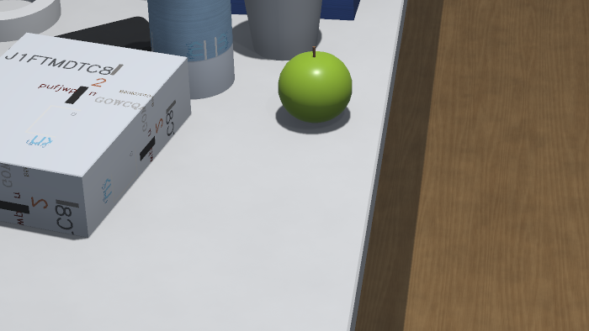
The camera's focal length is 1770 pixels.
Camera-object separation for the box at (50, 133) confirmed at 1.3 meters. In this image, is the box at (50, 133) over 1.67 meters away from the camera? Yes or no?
no
